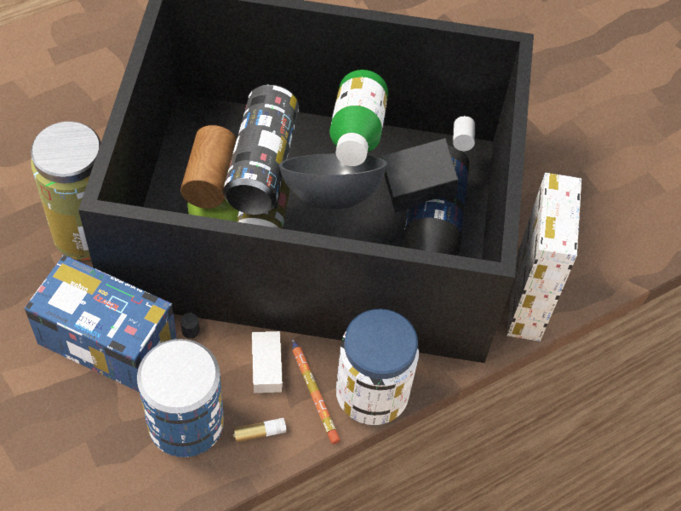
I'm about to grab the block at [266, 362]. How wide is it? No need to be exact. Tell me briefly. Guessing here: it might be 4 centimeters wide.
Something like 3 centimeters.
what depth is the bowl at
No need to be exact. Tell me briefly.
It's 105 centimeters away.
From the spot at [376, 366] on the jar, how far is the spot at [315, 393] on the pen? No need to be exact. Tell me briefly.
Around 12 centimeters, point to point.
